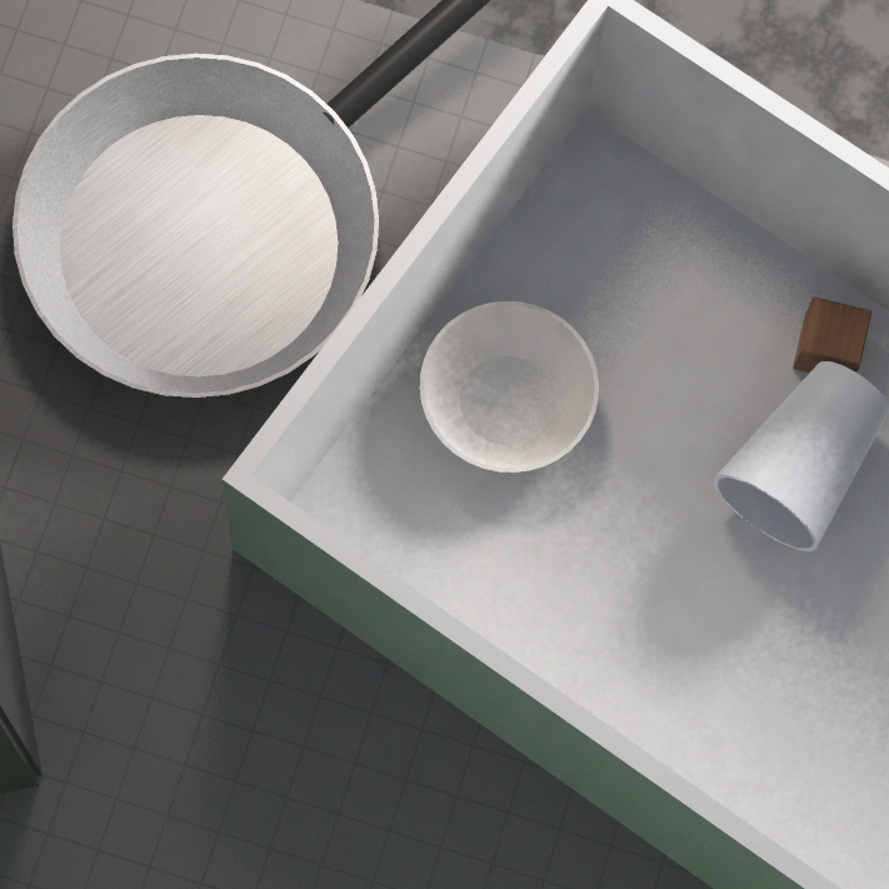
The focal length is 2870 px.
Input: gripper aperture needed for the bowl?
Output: 0.12 meters
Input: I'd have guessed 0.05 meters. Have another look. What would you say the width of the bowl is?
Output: 0.12 meters
